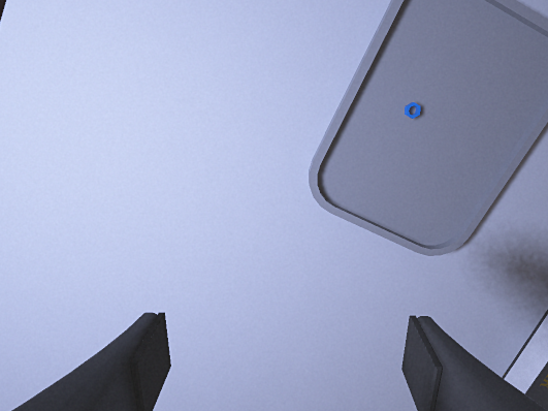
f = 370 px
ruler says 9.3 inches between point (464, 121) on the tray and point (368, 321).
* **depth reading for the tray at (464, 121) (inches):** 13.6
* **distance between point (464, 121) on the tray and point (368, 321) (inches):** 9.3
